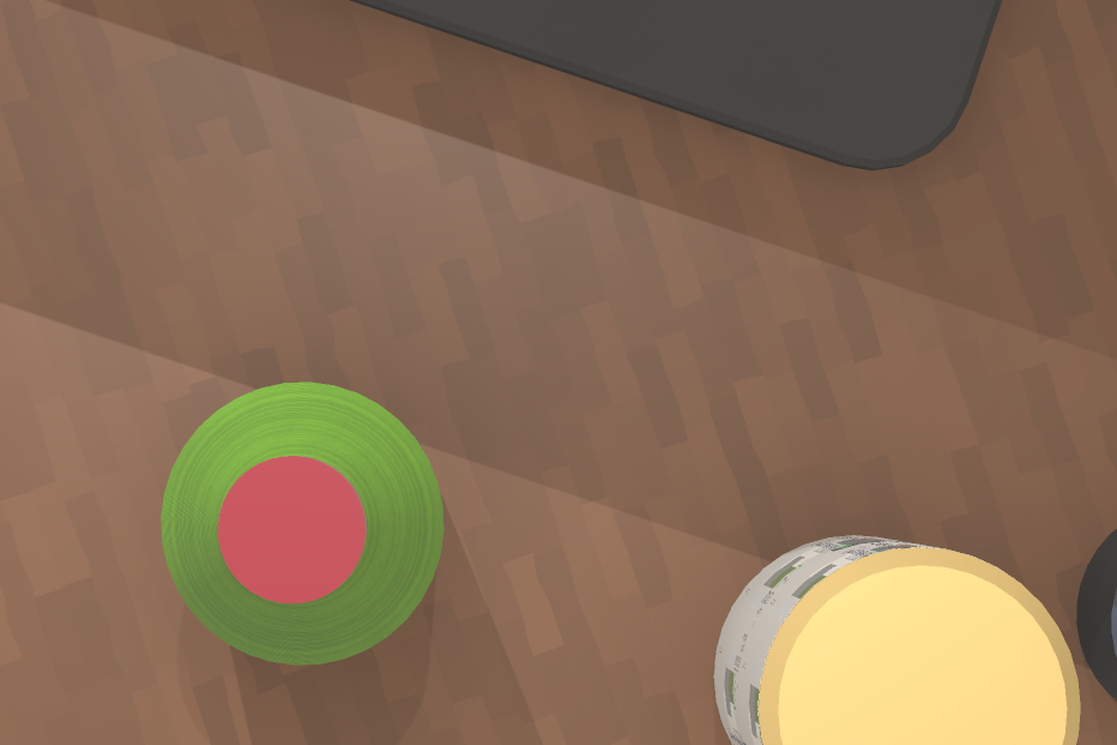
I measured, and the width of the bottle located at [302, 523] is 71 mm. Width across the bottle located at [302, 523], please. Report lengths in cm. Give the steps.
Physical span = 7.1 cm (as stated)
So the width is 7.1 cm.
